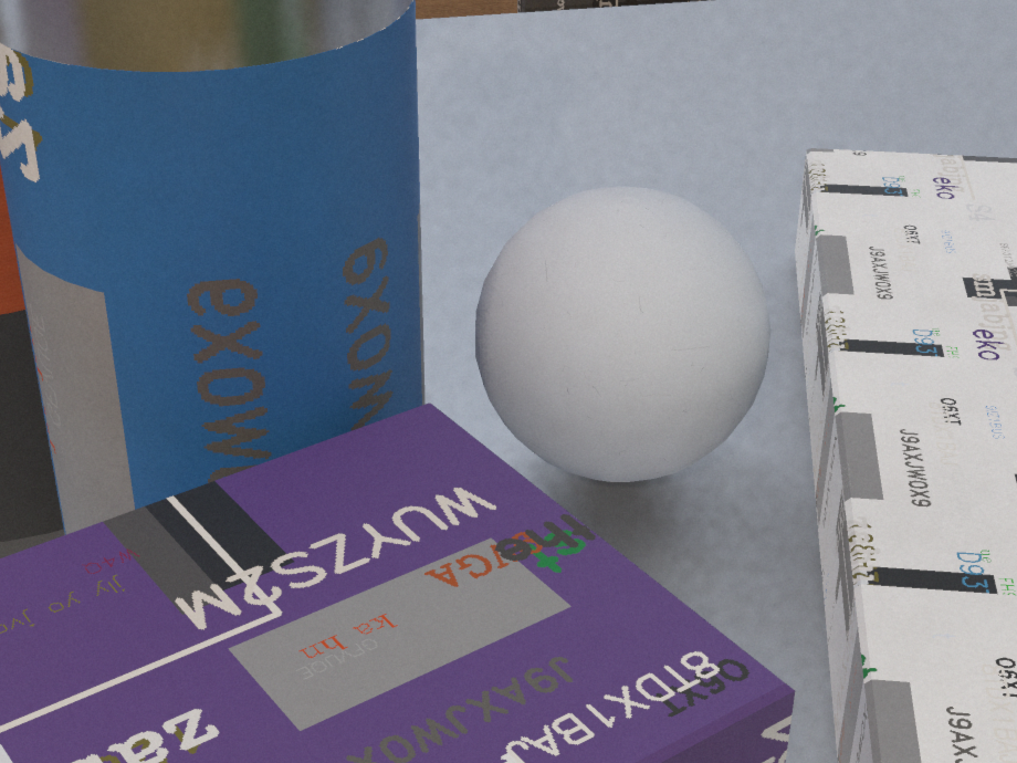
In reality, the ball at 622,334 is 4.6cm wide.
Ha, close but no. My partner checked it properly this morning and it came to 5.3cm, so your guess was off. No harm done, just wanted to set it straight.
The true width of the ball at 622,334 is 5.3cm.
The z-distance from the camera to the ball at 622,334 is 28.1cm.
